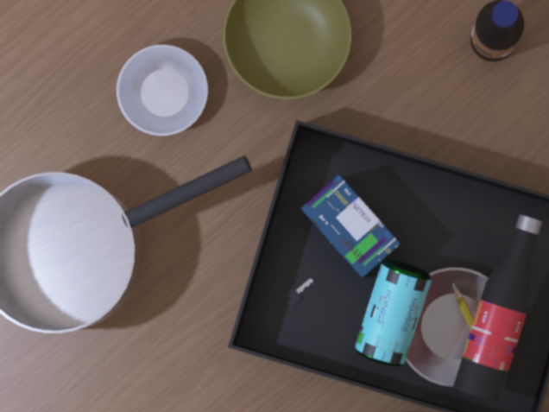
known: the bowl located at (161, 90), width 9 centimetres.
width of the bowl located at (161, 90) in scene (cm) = 9
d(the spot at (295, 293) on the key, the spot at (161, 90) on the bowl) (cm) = 24
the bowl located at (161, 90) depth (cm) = 194
